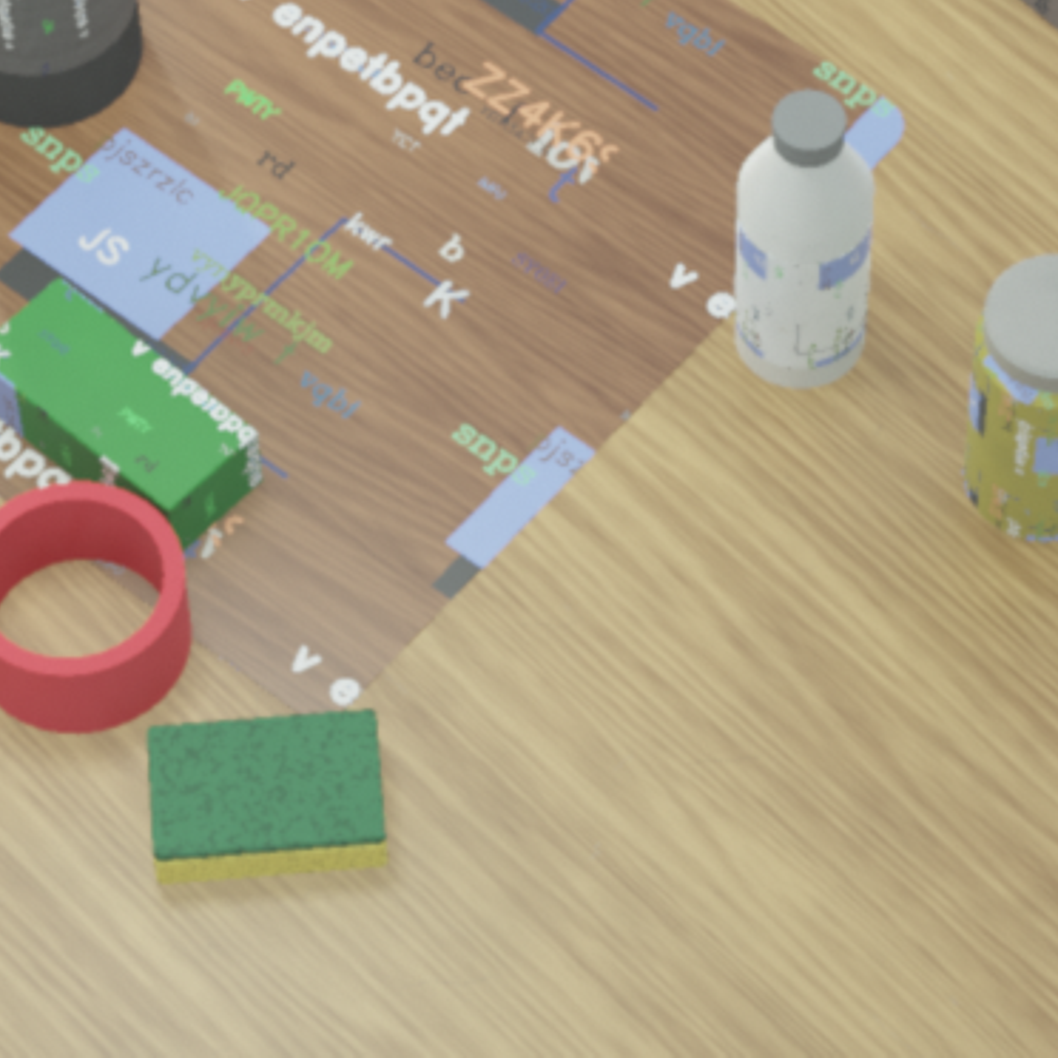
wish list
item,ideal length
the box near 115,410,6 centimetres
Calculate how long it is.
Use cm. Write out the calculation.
Depth ≈ 234.3 cm
Opposite edges: (2, 327), (232, 508)
Apparent size = √((232 - 2)² + (508 - 327)²) = 293 px
Focal length ≈ 5570 px
True size = depth × apparent size / focal length = 234.3 × 293 / 5570 = 12.3 cm
